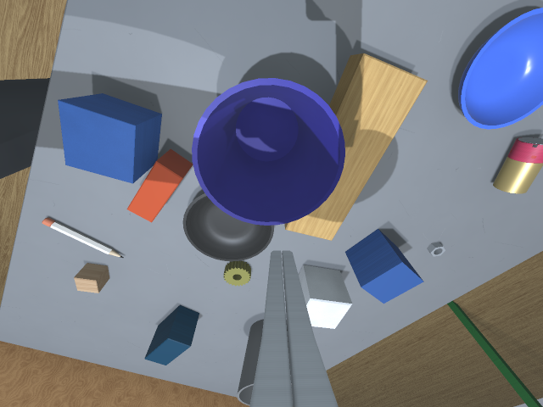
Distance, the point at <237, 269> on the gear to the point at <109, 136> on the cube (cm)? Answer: roughly 19.5 centimetres
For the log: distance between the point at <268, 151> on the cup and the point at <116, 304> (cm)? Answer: roughly 33.1 centimetres
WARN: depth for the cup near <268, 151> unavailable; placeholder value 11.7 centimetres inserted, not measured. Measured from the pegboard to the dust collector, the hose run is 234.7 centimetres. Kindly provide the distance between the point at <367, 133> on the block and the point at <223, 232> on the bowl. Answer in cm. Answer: roughly 18.4 centimetres
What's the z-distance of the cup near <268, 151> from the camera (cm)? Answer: roughly 21.2 centimetres
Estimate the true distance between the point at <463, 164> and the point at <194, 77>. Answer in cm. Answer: roughly 27.6 centimetres
